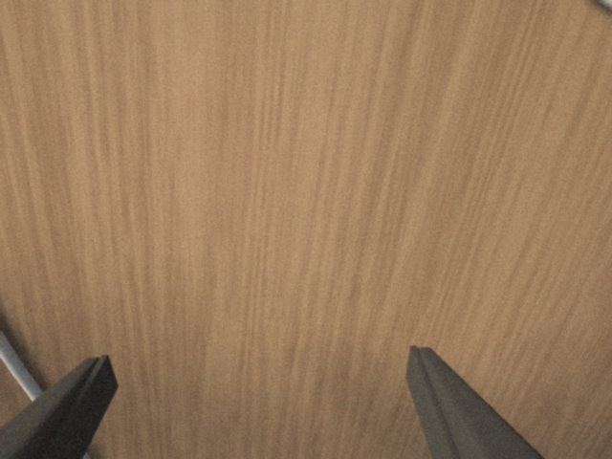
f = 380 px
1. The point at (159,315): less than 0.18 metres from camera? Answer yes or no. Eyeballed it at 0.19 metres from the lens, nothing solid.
Yes
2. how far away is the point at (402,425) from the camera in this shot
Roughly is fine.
About 0.17 metres
